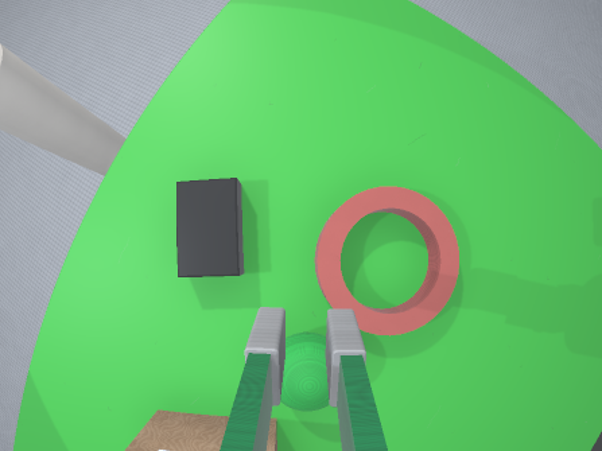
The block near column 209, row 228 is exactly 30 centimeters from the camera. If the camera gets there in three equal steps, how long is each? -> 10 centimeters
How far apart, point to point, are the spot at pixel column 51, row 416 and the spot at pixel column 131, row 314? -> 20.1 centimeters
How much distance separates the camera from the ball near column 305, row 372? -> 25.7 centimeters
